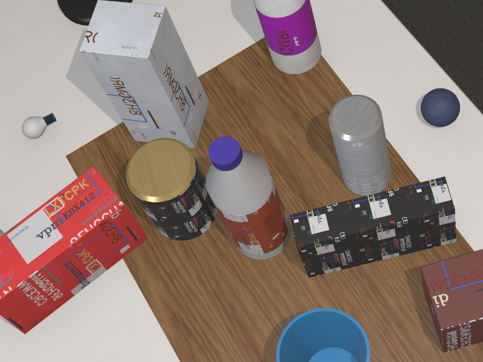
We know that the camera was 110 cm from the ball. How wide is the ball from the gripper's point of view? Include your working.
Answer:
Depth ≈ 110.0 cm (your figure)
Endpoints: (421, 107), (459, 107)
Apparent span = 459 - 421 = 38 px
Focal length ≈ 1010 px
True span = depth · apparent span / focal length = 110.0 · 38 / 1010 = 4.1 cm
